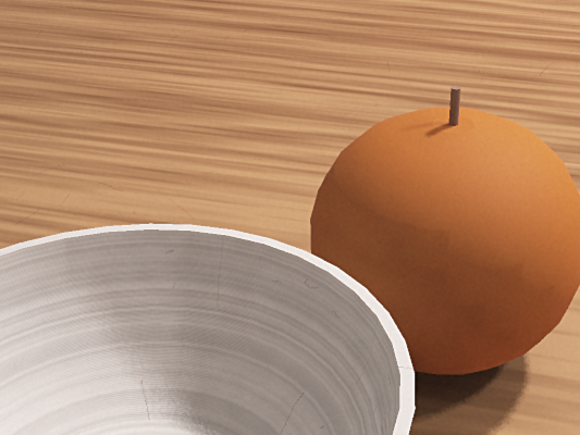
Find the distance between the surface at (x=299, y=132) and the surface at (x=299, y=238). 8.8 cm
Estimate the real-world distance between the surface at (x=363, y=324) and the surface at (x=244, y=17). 35.4 cm
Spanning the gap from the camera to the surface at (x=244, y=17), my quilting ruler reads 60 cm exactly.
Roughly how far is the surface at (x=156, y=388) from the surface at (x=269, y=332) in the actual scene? 3.8 cm
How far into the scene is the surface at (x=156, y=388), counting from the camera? 28.1 cm
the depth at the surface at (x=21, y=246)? 27.4 cm
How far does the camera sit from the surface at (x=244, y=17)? 60 cm
